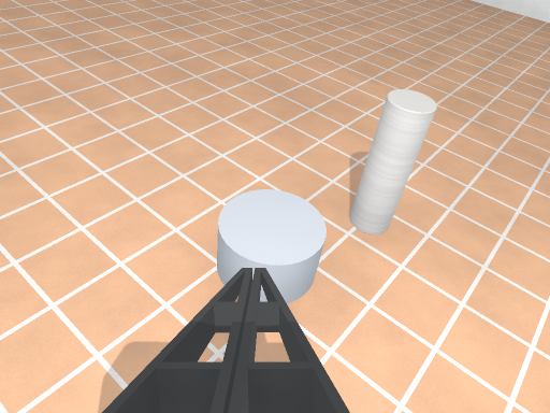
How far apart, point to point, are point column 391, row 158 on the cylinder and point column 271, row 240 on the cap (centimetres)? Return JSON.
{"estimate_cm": 8}
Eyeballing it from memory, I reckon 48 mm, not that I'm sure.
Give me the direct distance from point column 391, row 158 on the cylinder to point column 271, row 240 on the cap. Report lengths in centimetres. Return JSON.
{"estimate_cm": 8}
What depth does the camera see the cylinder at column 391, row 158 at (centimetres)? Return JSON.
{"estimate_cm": 22.3}
